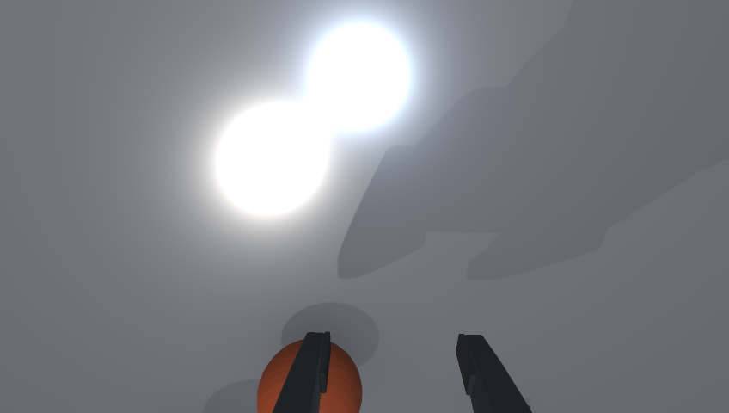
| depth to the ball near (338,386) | 0.137 metres |
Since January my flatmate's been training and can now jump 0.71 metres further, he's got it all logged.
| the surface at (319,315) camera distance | 0.161 metres |
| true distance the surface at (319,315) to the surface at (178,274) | 0.061 metres |
